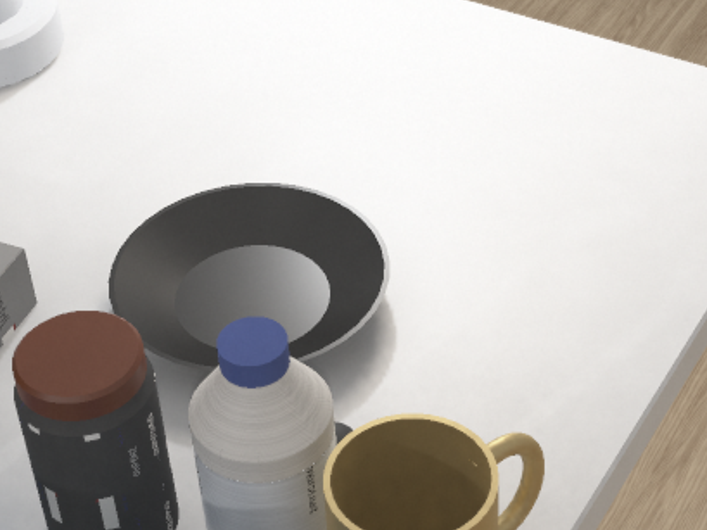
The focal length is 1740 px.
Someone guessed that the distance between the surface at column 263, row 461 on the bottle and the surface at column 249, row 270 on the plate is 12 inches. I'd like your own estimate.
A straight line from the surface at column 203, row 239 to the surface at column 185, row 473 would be 6.5 inches long.
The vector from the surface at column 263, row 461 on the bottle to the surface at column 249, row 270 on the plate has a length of 9.4 inches.
